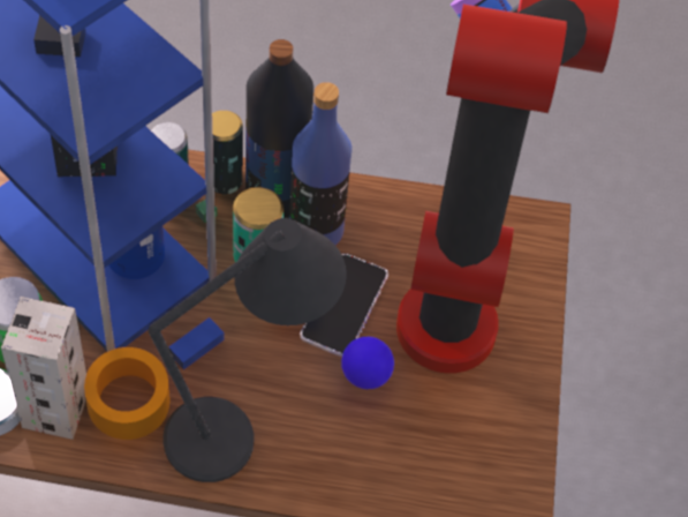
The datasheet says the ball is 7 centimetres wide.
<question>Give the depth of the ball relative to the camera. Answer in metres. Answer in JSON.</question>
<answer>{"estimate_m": 2.01}</answer>
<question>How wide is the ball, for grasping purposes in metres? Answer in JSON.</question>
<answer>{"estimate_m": 0.07}</answer>
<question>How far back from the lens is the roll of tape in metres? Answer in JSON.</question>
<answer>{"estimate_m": 2.06}</answer>
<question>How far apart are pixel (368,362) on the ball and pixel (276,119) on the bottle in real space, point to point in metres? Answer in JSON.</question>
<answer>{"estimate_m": 0.35}</answer>
